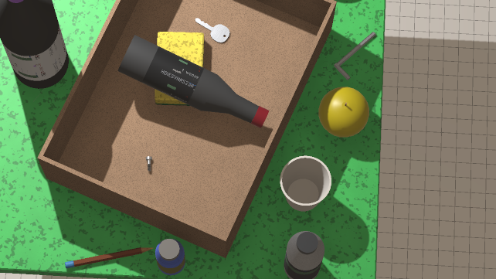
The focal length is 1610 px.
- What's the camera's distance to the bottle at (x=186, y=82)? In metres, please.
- Looks like 2.38 m.
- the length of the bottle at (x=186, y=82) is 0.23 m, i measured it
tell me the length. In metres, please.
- I'll go with the given 0.23 m.
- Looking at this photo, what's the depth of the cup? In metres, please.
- 2.43 m.
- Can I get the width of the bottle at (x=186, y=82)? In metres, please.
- 0.06 m wide.
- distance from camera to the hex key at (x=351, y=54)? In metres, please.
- That's 2.47 m.
